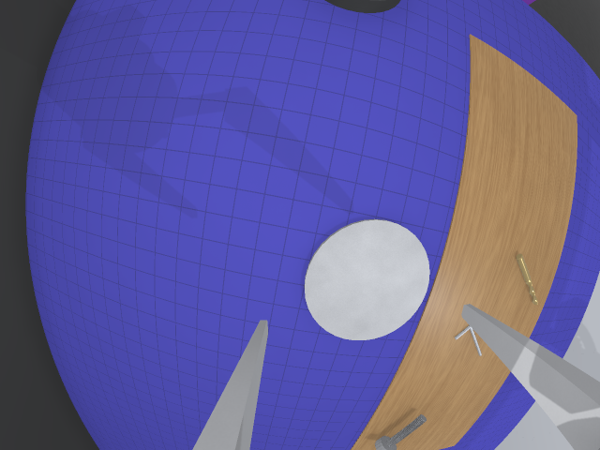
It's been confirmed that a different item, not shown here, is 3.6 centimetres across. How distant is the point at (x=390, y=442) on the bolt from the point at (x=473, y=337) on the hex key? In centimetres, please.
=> Just about 16.5 centimetres.
